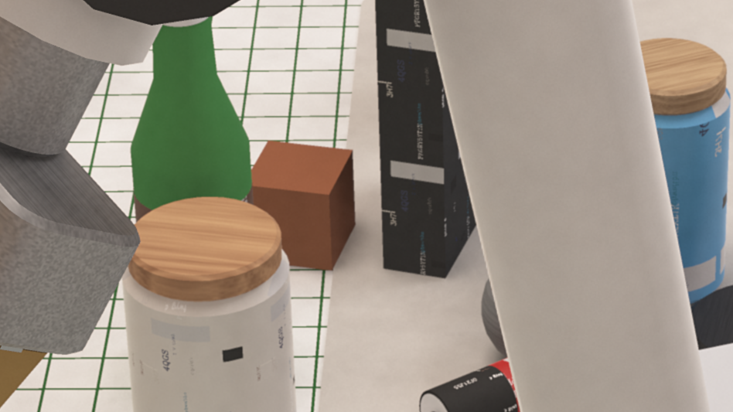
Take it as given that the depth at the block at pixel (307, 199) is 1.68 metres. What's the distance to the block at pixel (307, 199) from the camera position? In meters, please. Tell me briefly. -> The answer is 1.68 metres.
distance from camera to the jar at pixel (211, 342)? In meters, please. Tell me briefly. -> That's 1.46 metres.
